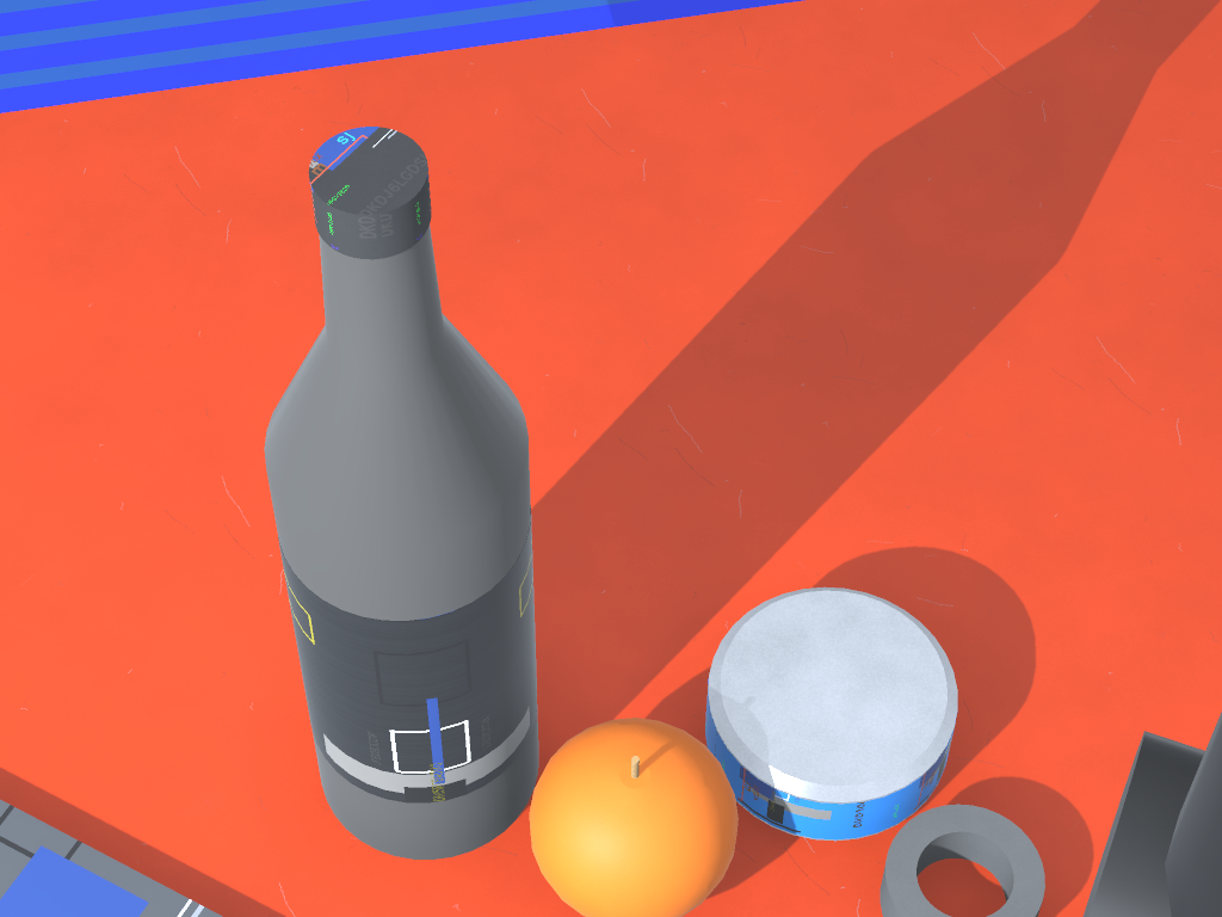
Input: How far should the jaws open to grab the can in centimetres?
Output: 8 centimetres
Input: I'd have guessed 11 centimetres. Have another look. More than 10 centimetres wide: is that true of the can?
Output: no
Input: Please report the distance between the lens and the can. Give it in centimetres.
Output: 85 centimetres
